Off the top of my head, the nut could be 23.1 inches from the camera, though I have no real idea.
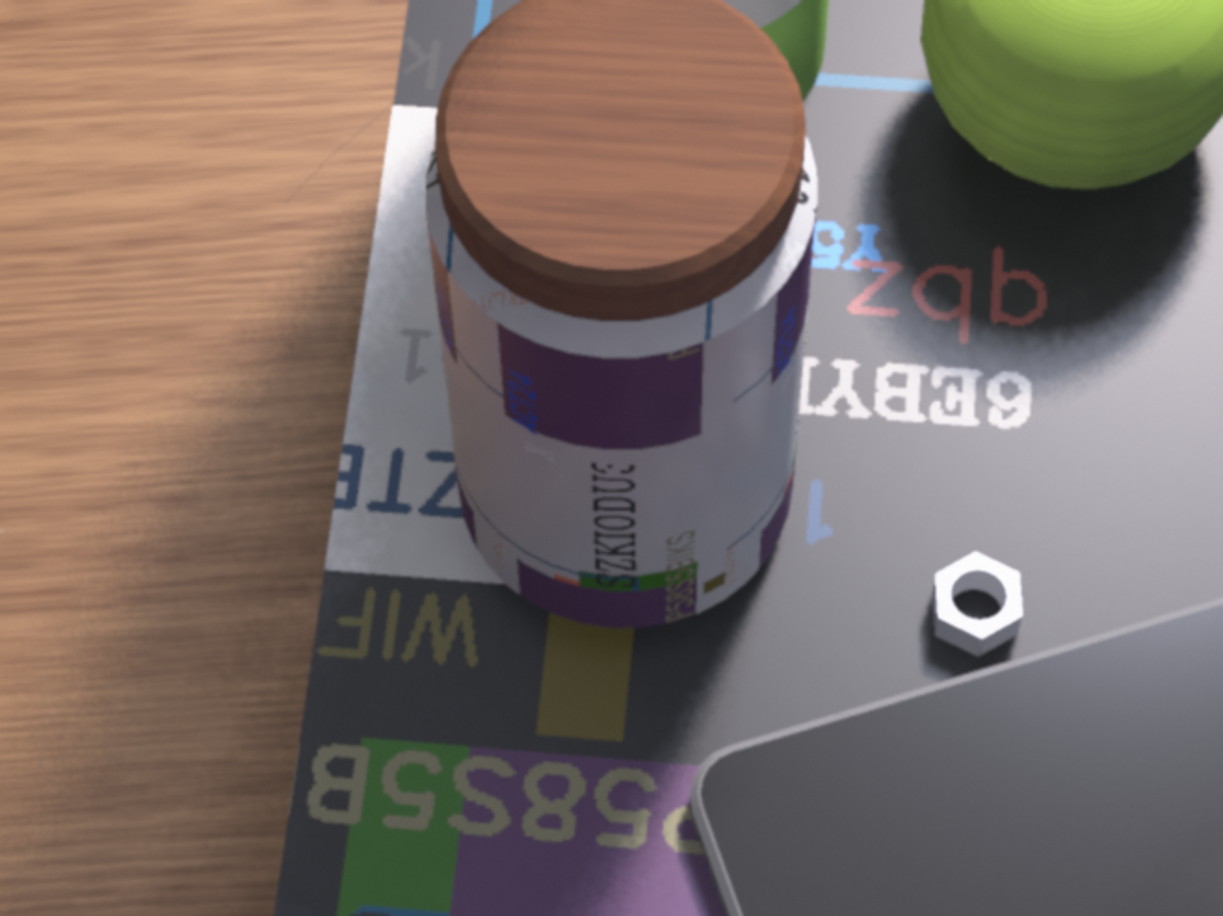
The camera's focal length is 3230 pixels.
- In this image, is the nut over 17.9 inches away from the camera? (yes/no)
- Yes
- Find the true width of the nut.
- 0.7 inches
